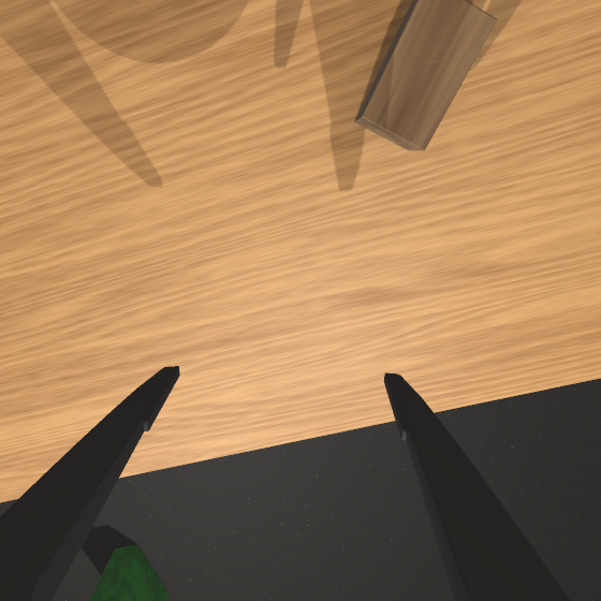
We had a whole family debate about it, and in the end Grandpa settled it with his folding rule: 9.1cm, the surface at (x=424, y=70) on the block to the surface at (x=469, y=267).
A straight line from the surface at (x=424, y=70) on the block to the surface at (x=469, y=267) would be 9.1cm long.
